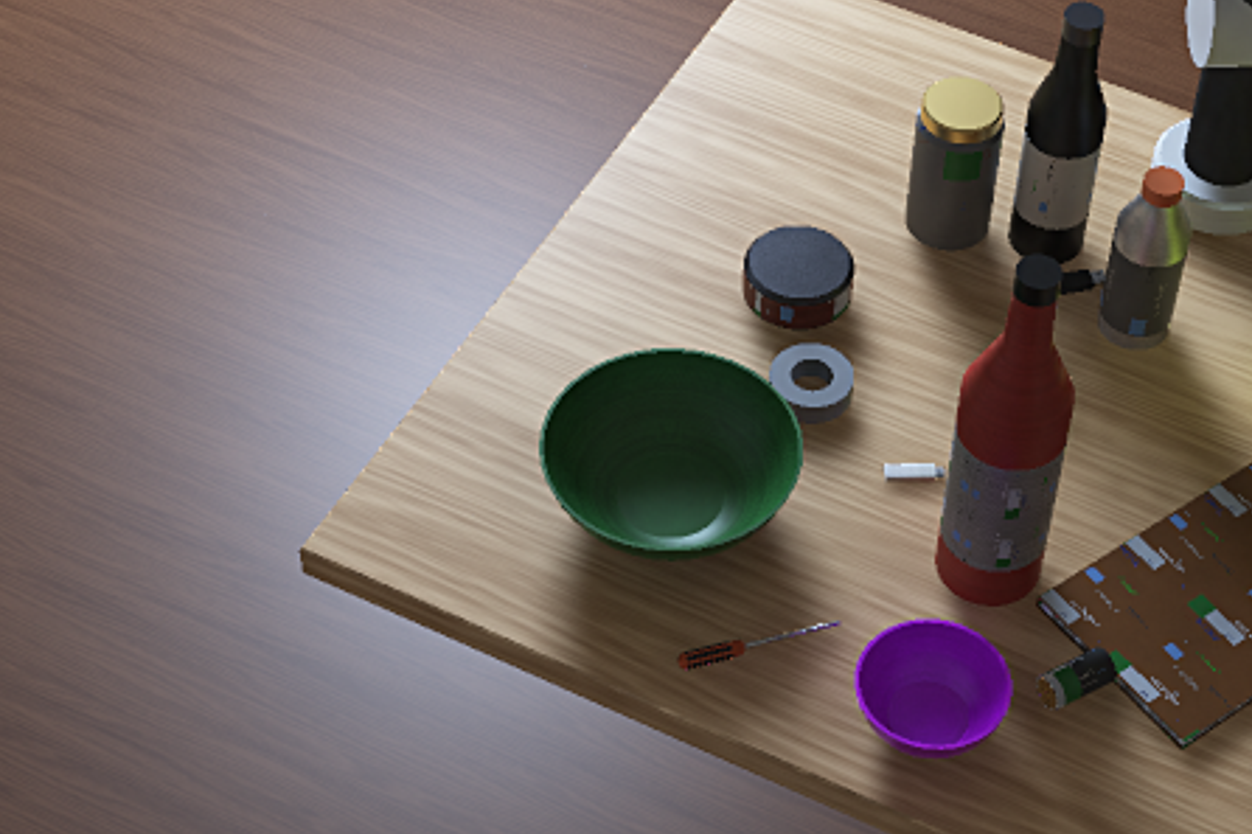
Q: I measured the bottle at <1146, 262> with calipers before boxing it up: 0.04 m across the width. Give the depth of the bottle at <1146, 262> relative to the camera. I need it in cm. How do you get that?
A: True size = 4.0 cm (from the question)
Edges: (1113, 249), (1184, 266)
Size in pixels = sqrt((1184 - 1113)^2 + (266 - 249)^2) = 73 px
Focal length: about 2690 px
Depth = focal length * true size / size in pixels = 2690 * 4.0 / 73 = 147.4 cm
